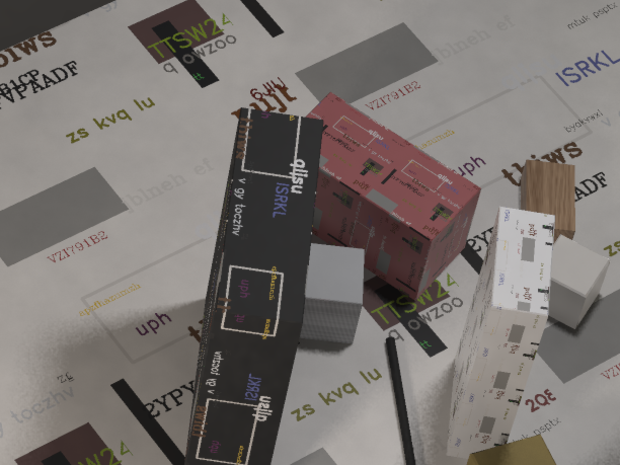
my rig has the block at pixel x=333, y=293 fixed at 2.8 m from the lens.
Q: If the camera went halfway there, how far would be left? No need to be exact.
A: 1.4 m
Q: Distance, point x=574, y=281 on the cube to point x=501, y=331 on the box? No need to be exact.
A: 0.2 m
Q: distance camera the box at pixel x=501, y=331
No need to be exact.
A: 2.6 m
